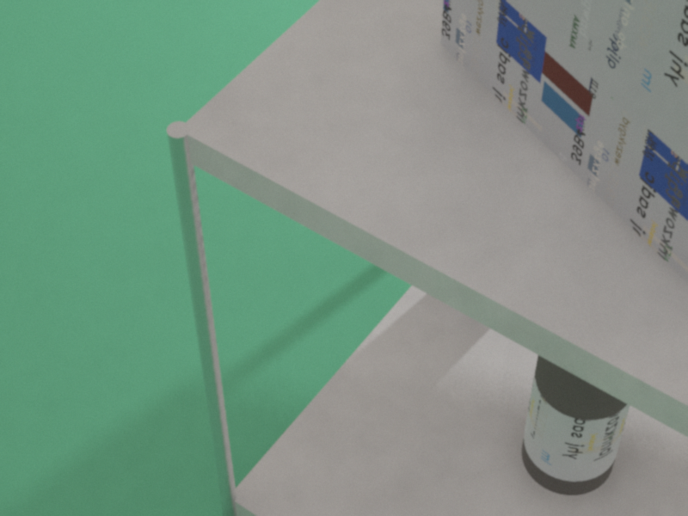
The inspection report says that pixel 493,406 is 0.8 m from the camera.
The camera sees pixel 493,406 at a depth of 0.8 m.
